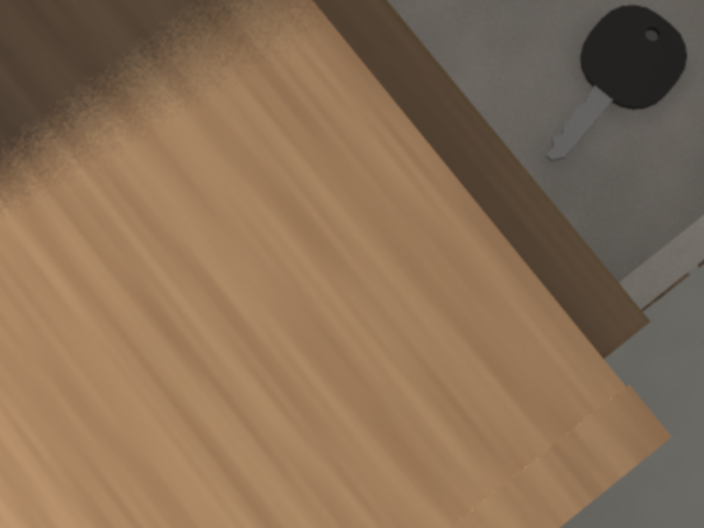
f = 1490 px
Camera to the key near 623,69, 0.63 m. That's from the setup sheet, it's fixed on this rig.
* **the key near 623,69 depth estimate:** 0.63 m.
